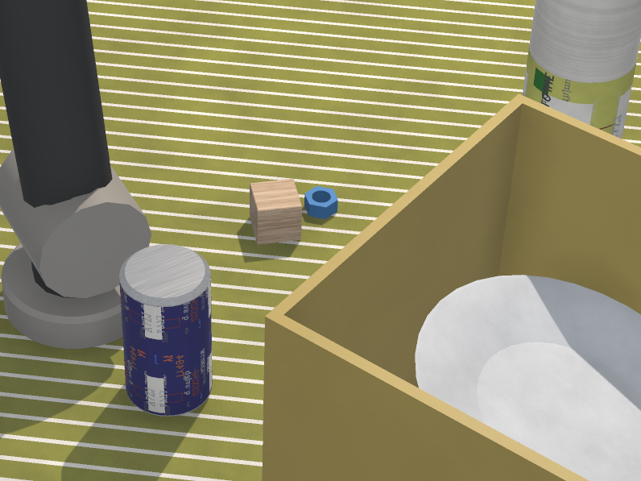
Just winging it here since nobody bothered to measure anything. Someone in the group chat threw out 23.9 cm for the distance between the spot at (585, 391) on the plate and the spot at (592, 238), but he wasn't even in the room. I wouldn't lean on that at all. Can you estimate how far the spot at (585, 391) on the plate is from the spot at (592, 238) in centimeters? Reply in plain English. A straight line from the spot at (585, 391) on the plate to the spot at (592, 238) would be 13.2 cm long.
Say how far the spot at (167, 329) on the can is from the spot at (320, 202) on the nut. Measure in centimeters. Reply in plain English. Measured in 3D, the distance from the spot at (167, 329) on the can to the spot at (320, 202) on the nut is 30 cm.
